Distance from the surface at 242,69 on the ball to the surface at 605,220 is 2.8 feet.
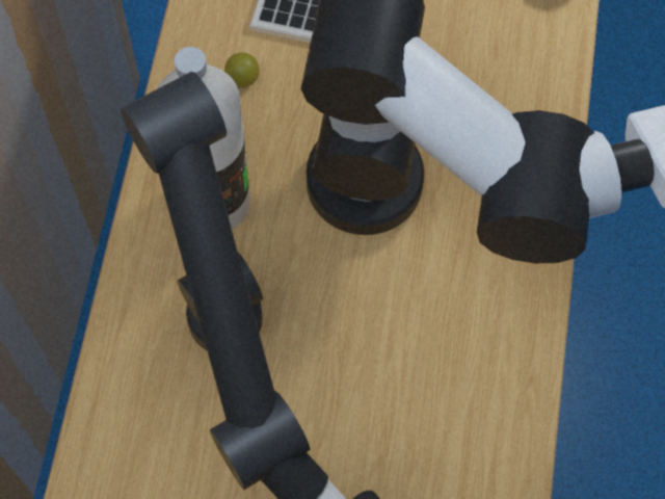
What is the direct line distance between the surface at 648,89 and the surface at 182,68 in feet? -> 3.9 feet
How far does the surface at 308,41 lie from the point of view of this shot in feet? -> 4.3 feet
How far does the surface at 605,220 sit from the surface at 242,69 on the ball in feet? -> 2.8 feet
